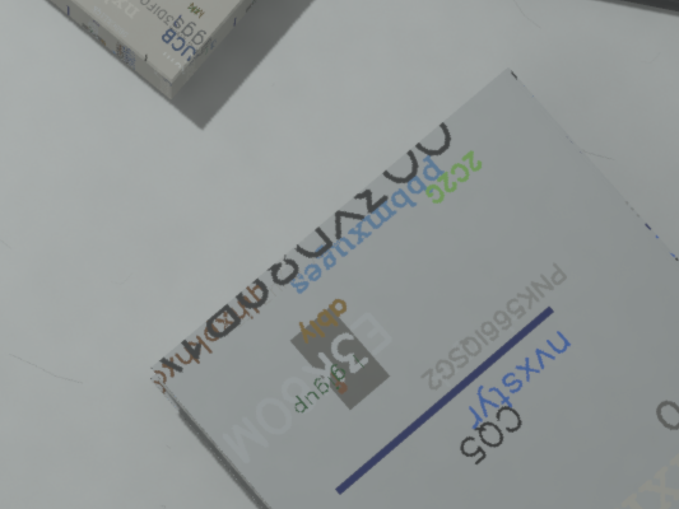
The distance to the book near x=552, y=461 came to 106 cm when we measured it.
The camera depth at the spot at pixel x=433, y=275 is 107 cm.
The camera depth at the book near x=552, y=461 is 106 cm.
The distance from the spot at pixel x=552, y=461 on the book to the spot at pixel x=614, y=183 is 8 cm.
